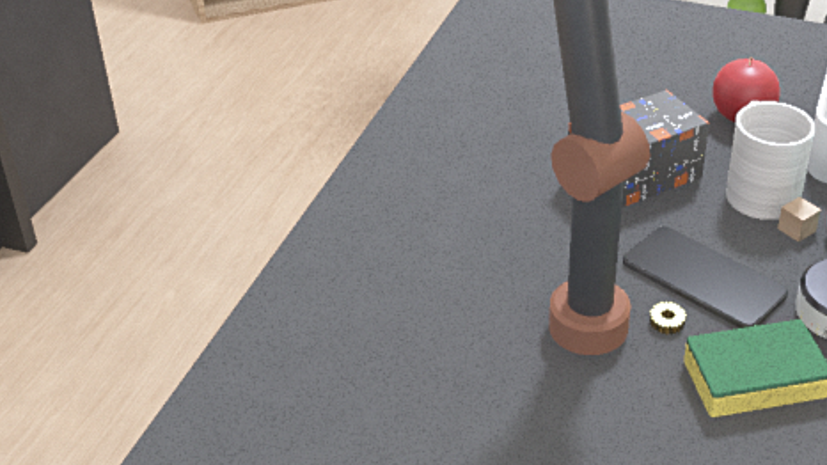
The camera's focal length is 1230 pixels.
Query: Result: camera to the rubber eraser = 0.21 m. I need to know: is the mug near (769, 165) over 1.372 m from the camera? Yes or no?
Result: no
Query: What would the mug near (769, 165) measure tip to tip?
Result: around 0.116 m
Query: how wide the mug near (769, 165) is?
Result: around 0.072 m
